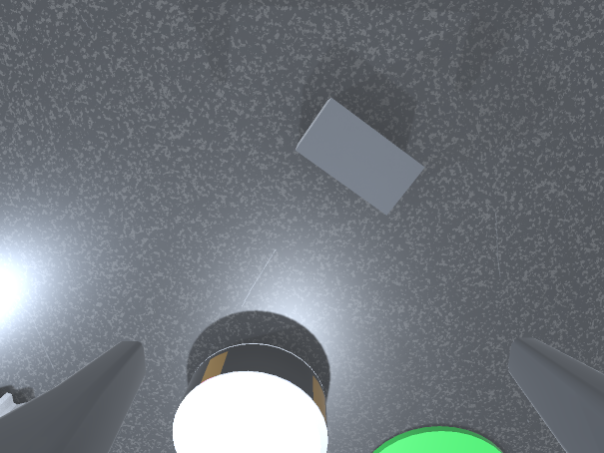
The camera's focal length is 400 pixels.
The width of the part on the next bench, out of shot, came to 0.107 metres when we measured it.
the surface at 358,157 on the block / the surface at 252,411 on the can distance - 0.141 metres.
